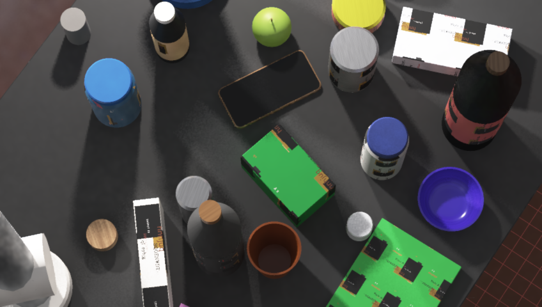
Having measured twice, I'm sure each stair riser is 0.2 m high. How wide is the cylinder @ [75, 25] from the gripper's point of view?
0.04 m
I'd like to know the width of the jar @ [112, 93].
0.08 m
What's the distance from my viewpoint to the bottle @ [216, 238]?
1.97 m
